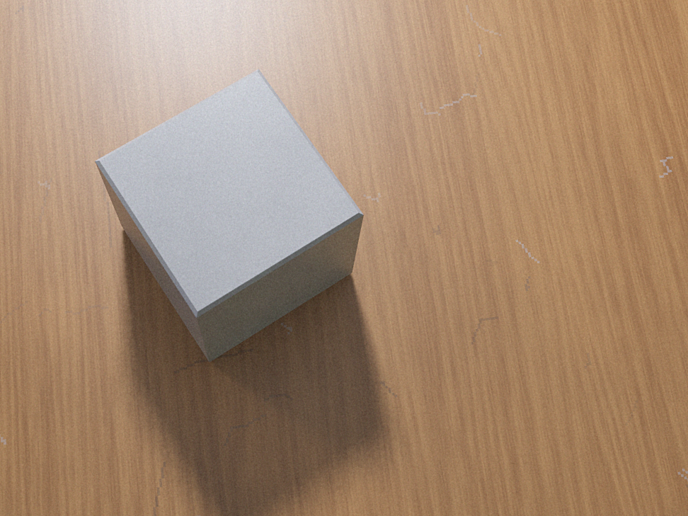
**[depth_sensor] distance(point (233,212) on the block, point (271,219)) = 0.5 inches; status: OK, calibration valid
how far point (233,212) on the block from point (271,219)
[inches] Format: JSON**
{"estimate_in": 0.5}

